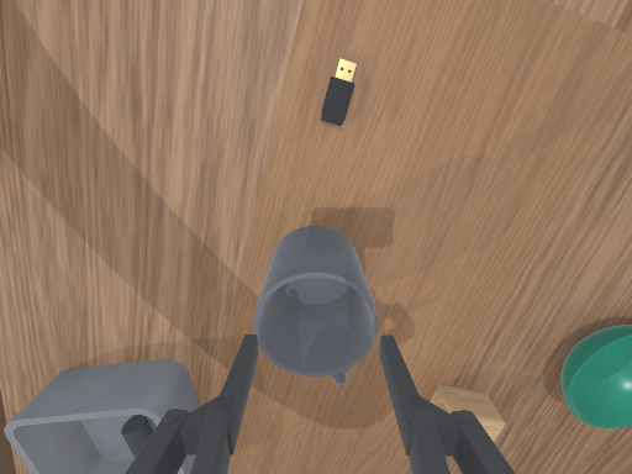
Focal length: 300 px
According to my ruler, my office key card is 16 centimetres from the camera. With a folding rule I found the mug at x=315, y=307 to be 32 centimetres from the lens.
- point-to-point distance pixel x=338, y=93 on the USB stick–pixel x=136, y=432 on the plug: 44.3 centimetres
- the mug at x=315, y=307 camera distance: 32 centimetres
